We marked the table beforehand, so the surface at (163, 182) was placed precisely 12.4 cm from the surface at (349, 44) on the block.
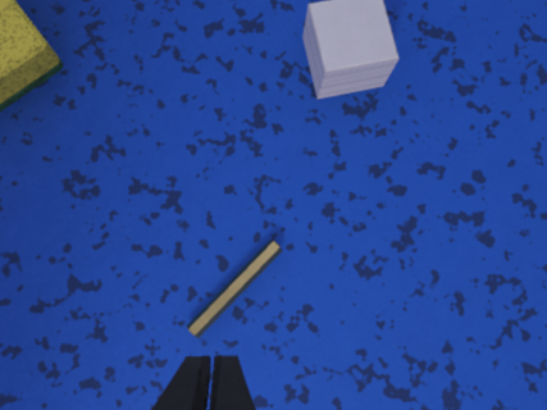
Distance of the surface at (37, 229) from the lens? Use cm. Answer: around 30.1 cm
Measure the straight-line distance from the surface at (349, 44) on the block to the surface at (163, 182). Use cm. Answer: 12.4 cm
